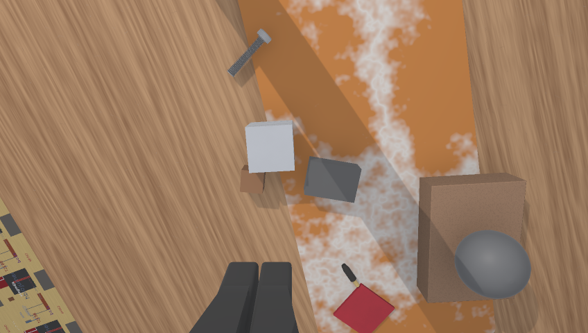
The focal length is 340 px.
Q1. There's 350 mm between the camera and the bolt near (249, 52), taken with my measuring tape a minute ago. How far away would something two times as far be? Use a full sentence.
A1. That would be 700 mm.

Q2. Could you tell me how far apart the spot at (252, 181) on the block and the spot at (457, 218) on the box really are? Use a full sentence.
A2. In the real scene, the spot at (252, 181) on the block and the spot at (457, 218) on the box are separated by 227 mm, point to point.

